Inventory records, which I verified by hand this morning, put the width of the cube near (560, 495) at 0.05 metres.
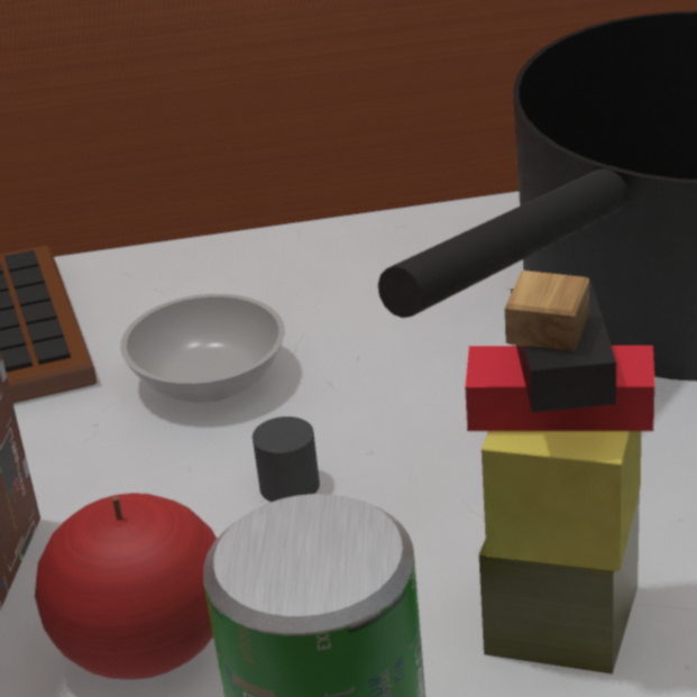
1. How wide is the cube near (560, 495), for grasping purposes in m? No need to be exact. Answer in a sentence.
No need to estimate: it's 0.05 metres.
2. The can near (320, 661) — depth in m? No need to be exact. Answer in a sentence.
The camera is 0.48 metres from the can near (320, 661).
